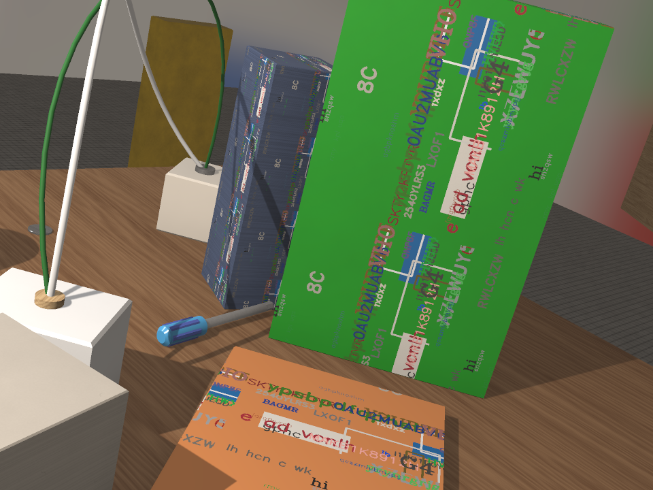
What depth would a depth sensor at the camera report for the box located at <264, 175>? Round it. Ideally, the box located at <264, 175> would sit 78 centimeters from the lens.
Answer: approx. 67 centimeters
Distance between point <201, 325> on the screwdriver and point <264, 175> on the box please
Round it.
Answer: approx. 13 centimeters
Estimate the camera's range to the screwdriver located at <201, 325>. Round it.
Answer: approx. 65 centimeters
